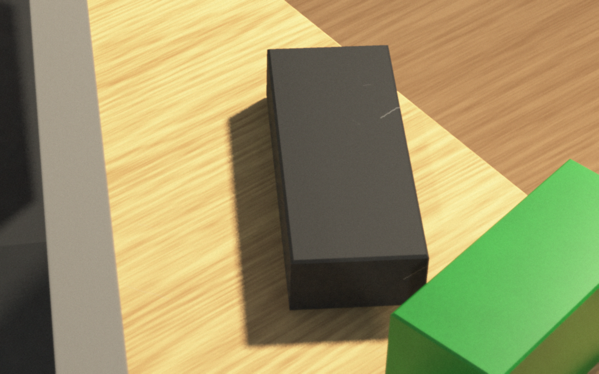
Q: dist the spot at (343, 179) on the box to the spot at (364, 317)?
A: 4.1 centimetres
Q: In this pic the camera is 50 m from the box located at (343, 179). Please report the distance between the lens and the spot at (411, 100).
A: 185.3 centimetres
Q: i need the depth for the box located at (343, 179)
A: I think there's been a mix-up: it looks like 49.6 centimetres, not 50 m.
